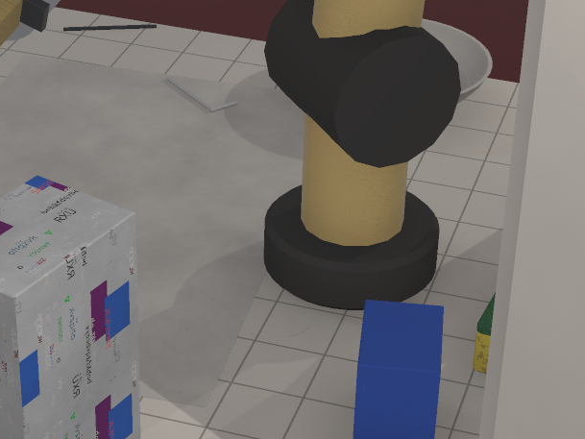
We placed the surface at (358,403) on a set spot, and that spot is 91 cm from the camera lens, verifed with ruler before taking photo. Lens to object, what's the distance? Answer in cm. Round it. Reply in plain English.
91 cm, as you mentioned.
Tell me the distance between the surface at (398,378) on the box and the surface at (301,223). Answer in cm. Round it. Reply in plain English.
I get 20 cm.
